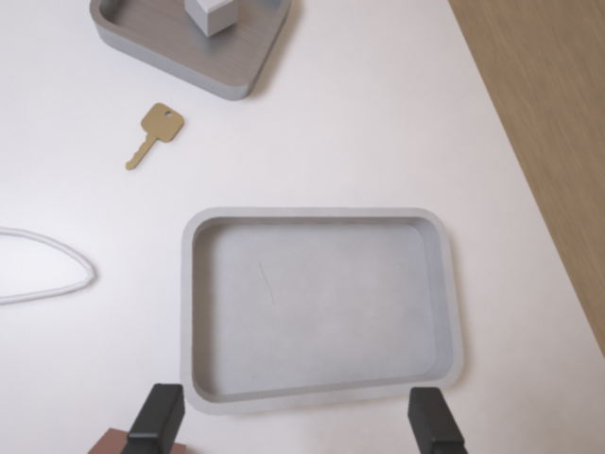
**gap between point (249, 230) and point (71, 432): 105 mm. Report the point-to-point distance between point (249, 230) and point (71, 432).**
105 mm

